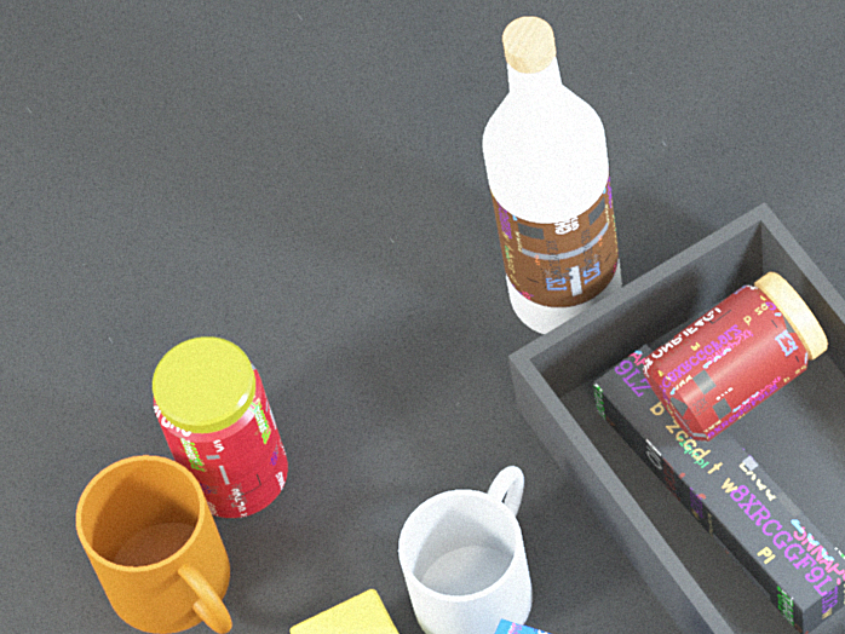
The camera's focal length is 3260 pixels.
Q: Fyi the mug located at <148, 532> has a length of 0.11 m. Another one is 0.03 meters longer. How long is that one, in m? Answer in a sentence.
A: Going by the figure you gave, it's 0.14 meters.
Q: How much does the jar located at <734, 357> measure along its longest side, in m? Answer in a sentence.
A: The longest visible dimension of the jar located at <734, 357> is 0.1 meters.
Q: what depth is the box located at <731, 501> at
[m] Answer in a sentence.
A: The camera is separated from the box located at <731, 501> by 1.94 meters.
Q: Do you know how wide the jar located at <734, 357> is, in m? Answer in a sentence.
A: Measured across, the jar located at <734, 357> comes to 0.06 meters.
